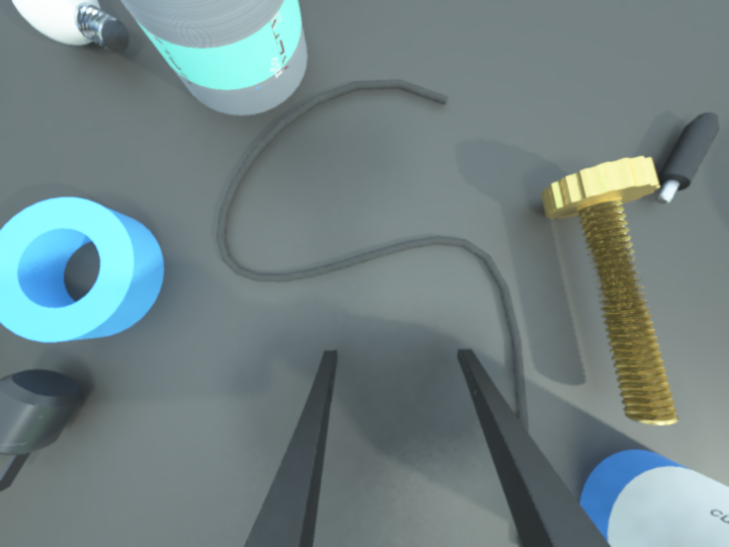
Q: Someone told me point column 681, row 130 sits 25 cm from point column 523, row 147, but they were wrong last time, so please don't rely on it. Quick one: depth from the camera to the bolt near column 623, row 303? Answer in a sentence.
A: The distance between the lens and the bolt near column 623, row 303 is 11.9 cm.
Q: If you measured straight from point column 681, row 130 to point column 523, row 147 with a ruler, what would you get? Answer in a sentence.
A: The straight-line distance between point column 681, row 130 and point column 523, row 147 is 8.3 cm.
